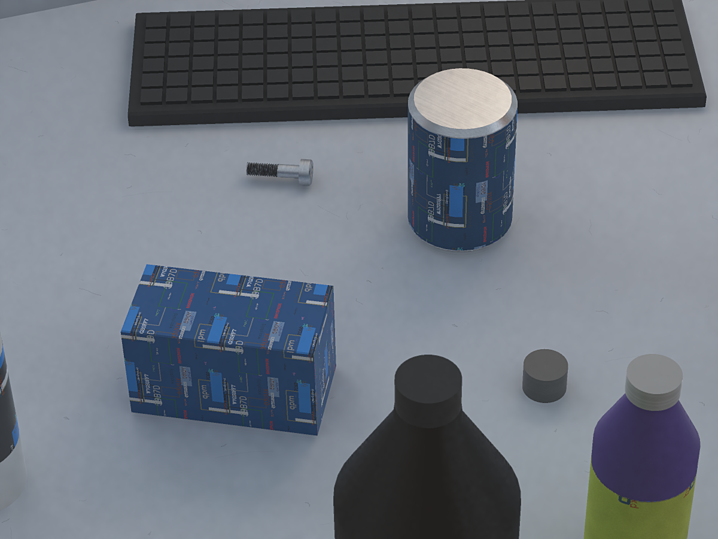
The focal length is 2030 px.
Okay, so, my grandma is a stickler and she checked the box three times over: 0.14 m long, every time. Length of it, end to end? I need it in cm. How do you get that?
Actual size ≈ 14.0 cm (from the question)
So the length is 14.0 cm.
